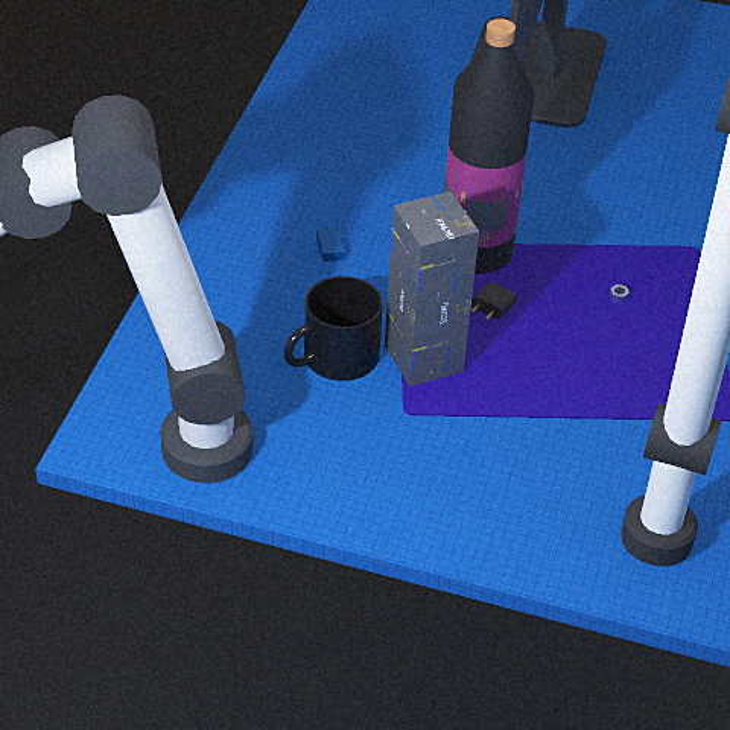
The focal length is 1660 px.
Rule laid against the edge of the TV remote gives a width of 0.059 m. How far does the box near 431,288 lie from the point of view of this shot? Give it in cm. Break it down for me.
Real span ≈ 9.2 cm
Endpoints: (388, 286), (471, 291)
Span in the image = sqrt((471 - 388)^2 + (291 - 286)^2) = 83 px
Depth = focal length * real span / span in the image = 1660 * 9.2 / 83 = 184.0 cm
